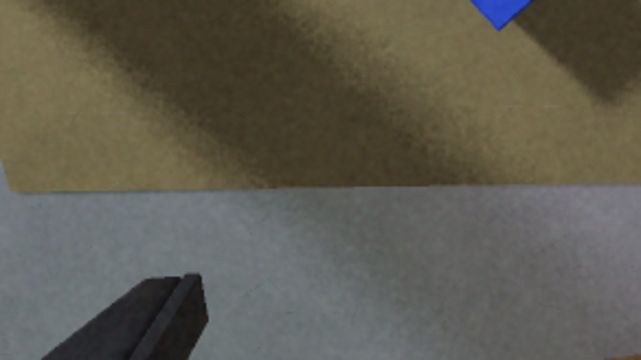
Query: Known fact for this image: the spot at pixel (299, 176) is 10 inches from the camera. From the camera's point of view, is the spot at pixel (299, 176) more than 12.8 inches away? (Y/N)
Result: N.
